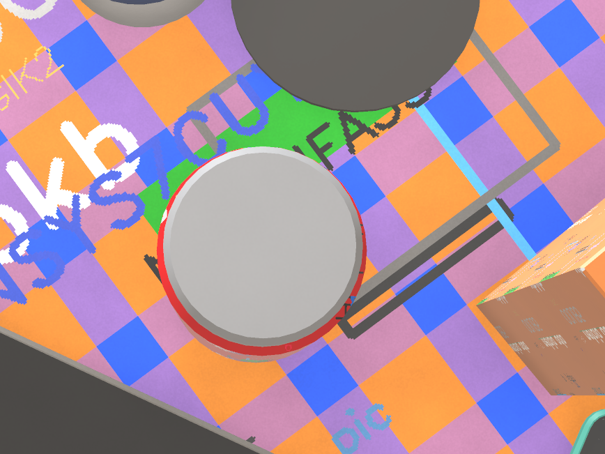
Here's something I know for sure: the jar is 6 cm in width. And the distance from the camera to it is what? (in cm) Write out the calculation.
Physical size = 6.0 cm (your figure)
Edge pixels: (174, 309), (348, 193)
Apparent size = sqrt((348 - 174)^2 + (309 - 193)^2) = 209 px
Focal length: about 1910 px
Distance from the camera = focal length * physical size / apparent size = 1910 * 6.0 / 209 = 54.8 cm
